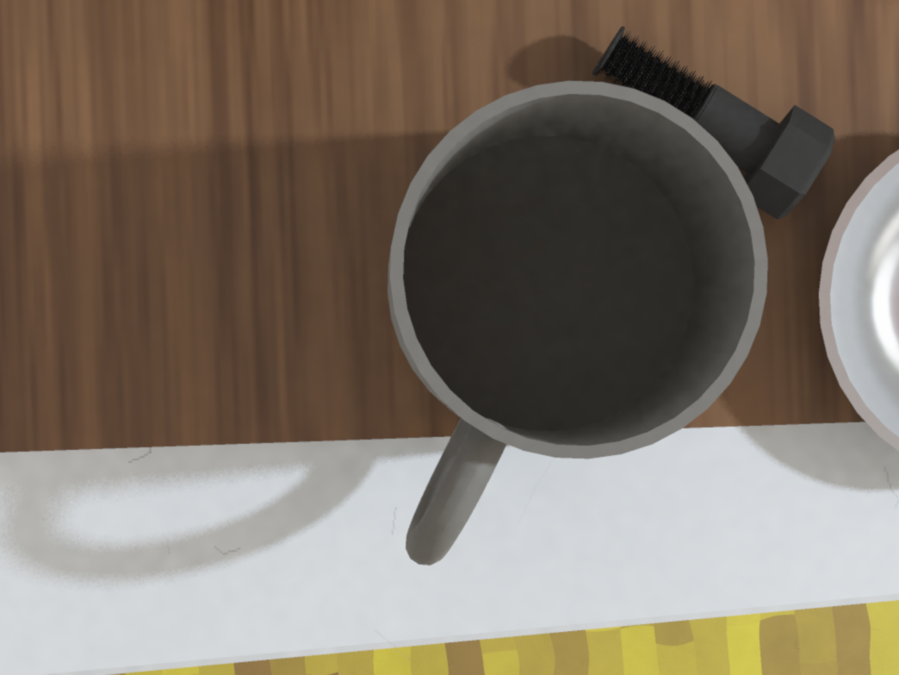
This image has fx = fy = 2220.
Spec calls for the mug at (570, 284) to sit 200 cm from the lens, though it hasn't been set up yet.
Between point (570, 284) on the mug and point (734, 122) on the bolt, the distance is 6.2 cm.
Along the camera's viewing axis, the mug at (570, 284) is 60.6 cm out.
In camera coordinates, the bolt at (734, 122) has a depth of 59 cm.
